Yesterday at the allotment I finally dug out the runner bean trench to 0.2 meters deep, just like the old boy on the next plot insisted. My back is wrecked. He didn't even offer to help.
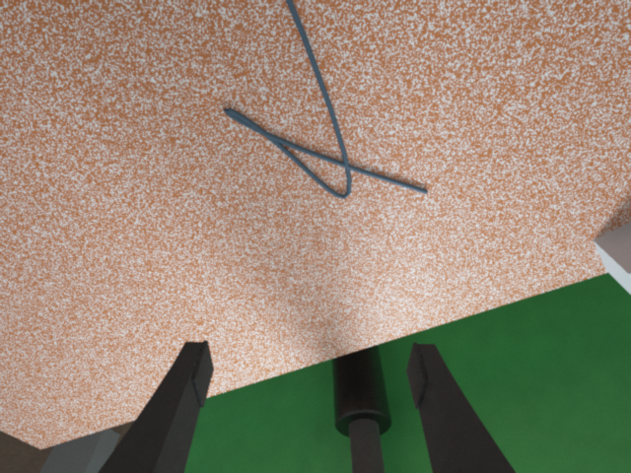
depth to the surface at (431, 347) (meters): 0.128
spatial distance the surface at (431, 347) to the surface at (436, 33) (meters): 0.235
